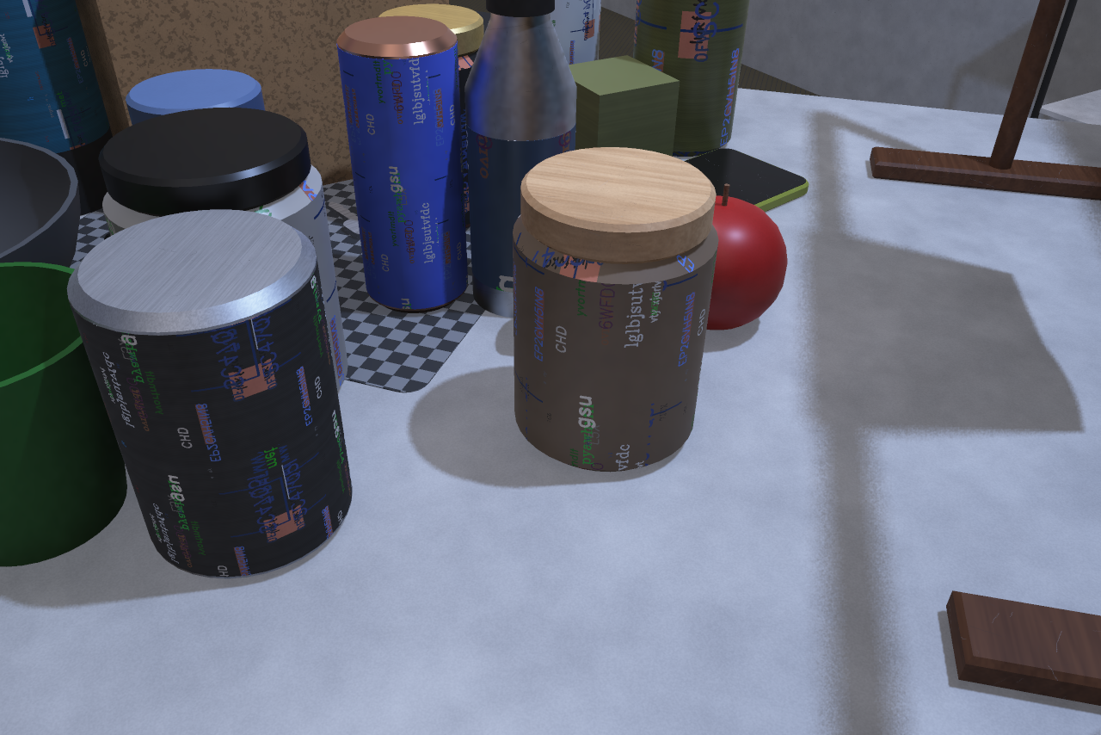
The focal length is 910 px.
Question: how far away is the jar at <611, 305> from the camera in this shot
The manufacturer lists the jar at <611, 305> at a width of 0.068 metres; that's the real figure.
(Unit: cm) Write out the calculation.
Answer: Physical span = 6.8 cm (given)
Edges: (513, 309), (709, 309)
Span in pixels = 709 − 513 = 196 px
Depth = focal length × physical span ÷ span in pixels = 910 × 6.8 ÷ 196 = 31.6 cm
